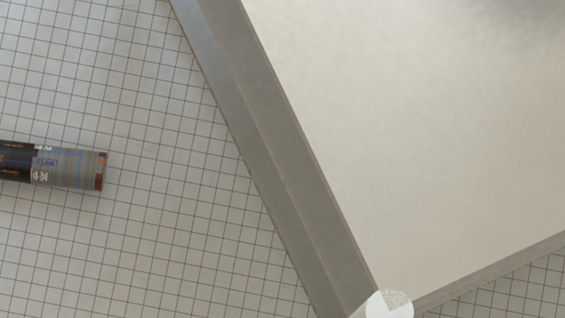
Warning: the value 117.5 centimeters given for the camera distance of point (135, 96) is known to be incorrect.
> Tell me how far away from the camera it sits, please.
It's roughly 103.9 centimeters from the lens.
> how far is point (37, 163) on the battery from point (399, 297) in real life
It comes to 31.6 centimeters.
